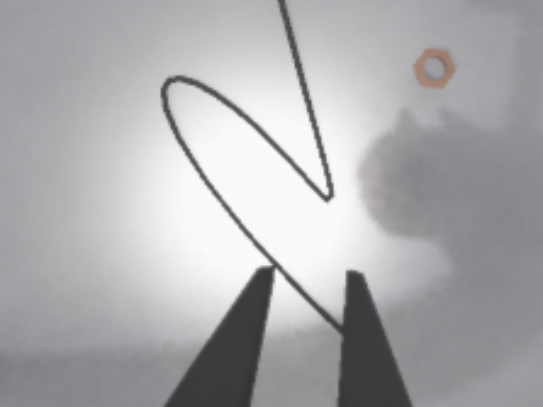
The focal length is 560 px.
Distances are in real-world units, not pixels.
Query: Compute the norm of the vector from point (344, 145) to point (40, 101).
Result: around 184 mm
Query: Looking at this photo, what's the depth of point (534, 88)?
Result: around 269 mm
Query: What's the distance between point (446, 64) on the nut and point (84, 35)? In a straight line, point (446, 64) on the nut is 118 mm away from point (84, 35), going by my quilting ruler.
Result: 118 mm
